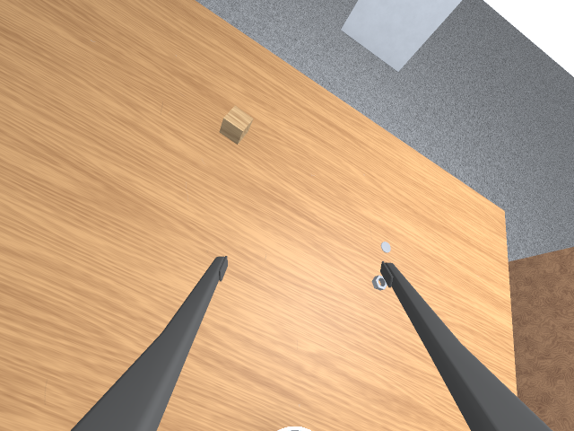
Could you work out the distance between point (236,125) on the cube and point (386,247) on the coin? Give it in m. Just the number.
0.307
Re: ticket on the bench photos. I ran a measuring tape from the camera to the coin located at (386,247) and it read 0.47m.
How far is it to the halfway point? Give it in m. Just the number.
0.235
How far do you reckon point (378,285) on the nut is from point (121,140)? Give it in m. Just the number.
0.408
